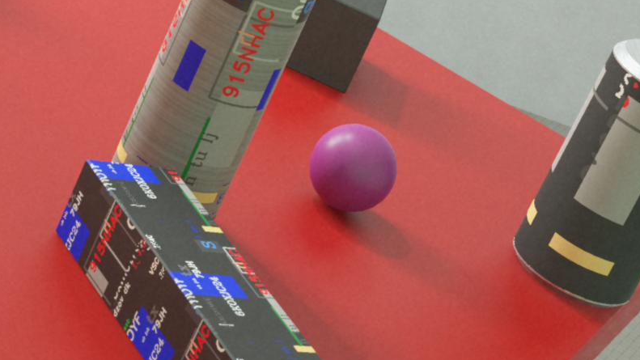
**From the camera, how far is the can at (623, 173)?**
about 115 centimeters

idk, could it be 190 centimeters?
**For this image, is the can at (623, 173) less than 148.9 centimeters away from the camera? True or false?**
true

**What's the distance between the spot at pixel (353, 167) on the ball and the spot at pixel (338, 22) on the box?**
about 16.5 centimeters

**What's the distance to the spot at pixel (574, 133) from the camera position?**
about 117.2 centimeters

